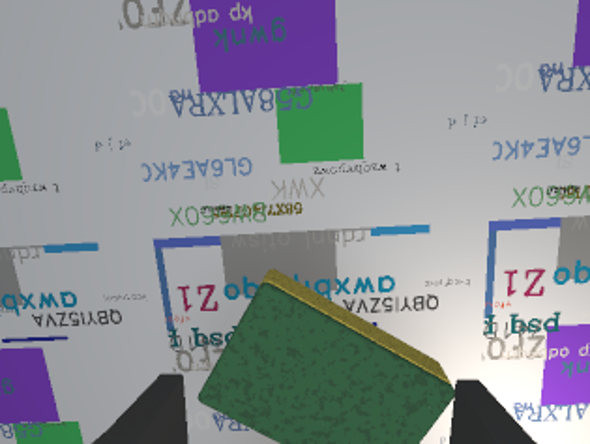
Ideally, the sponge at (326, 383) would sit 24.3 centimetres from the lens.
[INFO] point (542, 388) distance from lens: 22.4 centimetres.
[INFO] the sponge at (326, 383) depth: 19.7 centimetres.
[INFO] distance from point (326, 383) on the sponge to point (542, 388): 11.9 centimetres.
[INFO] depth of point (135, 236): 23.2 centimetres.
